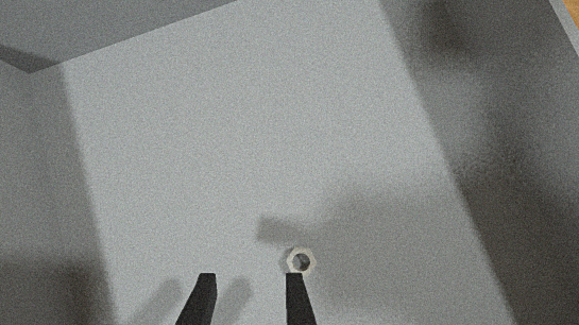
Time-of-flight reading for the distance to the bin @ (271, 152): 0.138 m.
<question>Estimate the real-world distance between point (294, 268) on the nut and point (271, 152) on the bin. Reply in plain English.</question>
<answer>0.051 m</answer>
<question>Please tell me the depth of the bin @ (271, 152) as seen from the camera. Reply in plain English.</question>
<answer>No need to estimate: it's 0.138 m.</answer>
